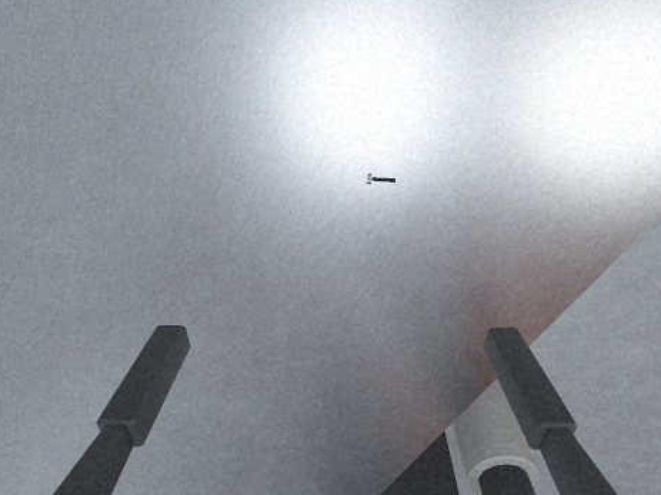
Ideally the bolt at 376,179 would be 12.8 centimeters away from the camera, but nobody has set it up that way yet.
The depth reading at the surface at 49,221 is 39.4 centimeters.
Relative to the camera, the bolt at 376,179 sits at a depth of 34.7 centimeters.
